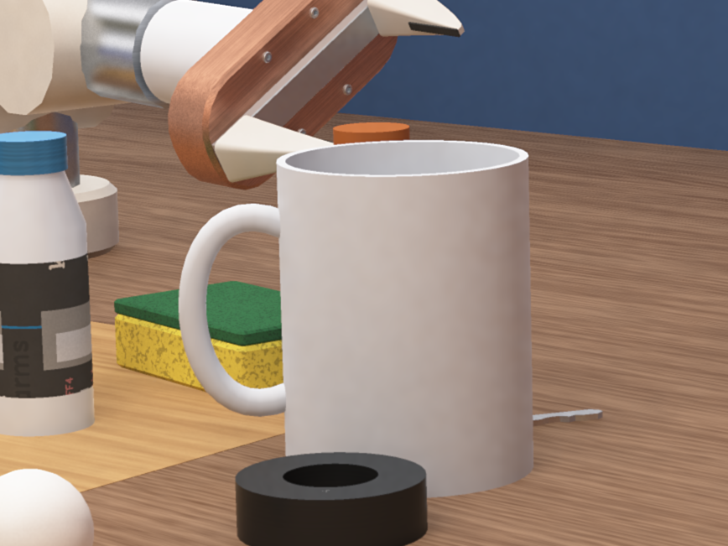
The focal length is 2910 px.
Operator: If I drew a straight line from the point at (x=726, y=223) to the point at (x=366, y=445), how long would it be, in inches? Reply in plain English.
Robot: Somewhere around 23.1 inches.
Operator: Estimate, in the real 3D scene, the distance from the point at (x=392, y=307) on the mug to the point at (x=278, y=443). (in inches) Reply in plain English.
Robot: Somewhere around 4.6 inches.
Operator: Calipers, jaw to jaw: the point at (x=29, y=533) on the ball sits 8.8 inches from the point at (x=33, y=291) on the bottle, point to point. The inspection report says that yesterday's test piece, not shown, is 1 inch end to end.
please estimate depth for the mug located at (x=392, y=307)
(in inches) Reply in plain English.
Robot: It's 37.5 inches away.
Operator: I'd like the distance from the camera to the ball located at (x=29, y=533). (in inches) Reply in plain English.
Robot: 33.1 inches from the camera.
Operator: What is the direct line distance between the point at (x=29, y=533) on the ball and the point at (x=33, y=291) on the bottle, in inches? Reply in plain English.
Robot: You said it's 8.8 inches.
